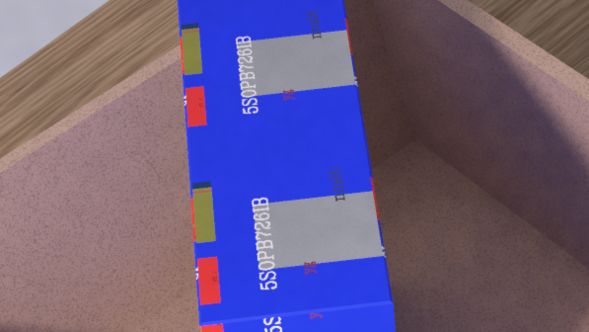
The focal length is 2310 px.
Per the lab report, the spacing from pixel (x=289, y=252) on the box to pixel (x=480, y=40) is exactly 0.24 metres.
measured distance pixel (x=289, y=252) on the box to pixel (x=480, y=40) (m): 0.24
